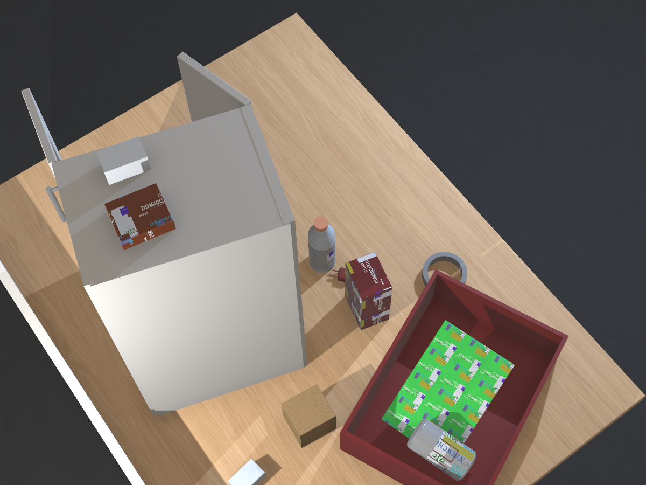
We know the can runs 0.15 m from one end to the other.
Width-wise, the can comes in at 0.08 m.
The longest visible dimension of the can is 0.15 m.
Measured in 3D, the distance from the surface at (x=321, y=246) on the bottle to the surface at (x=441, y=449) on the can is 0.58 m.
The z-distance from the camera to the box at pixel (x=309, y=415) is 2.42 m.
